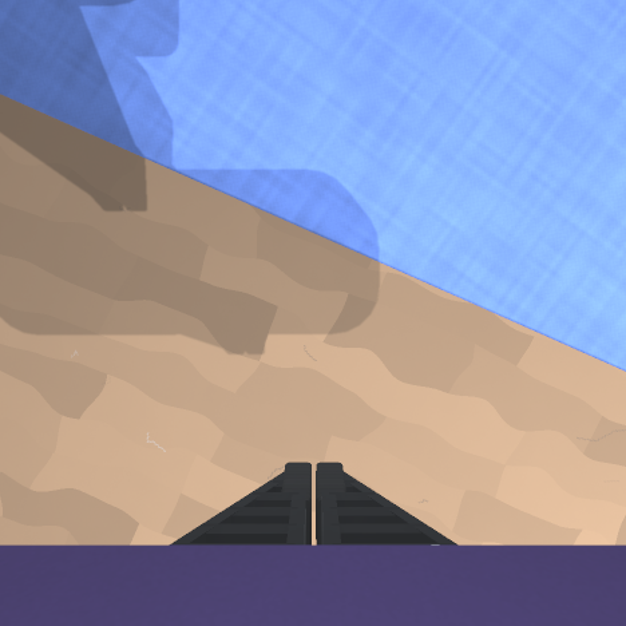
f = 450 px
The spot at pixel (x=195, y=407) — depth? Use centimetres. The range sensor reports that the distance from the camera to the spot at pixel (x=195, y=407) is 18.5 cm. 18.5
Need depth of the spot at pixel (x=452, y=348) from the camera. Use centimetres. 18.3
